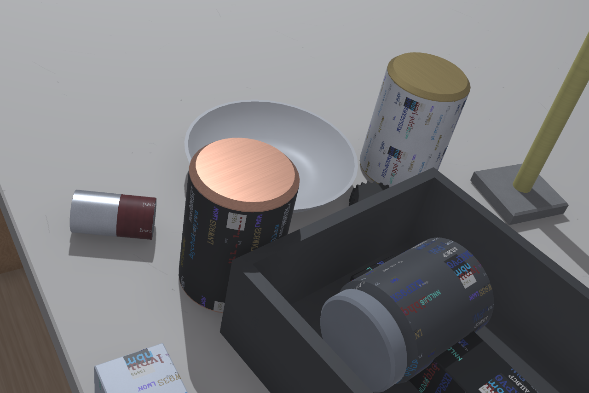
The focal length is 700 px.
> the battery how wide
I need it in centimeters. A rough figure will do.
3
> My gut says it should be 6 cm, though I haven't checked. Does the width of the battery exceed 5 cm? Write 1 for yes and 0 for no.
0
